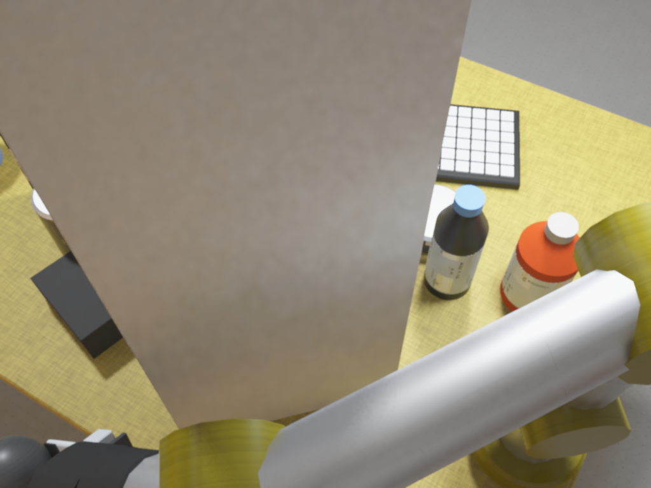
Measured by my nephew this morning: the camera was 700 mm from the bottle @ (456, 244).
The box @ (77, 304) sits 743 mm from the camera.
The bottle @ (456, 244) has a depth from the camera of 700 mm.
